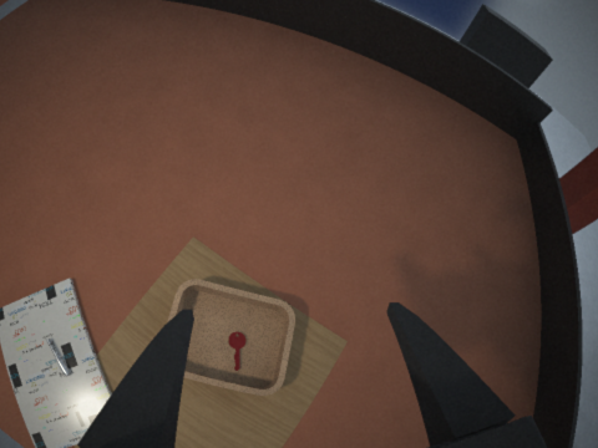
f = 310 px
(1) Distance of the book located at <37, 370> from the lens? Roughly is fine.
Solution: approx. 0.29 m
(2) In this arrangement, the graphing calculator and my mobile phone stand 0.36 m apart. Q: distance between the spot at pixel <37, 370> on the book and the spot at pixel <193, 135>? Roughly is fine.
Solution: approx. 0.47 m
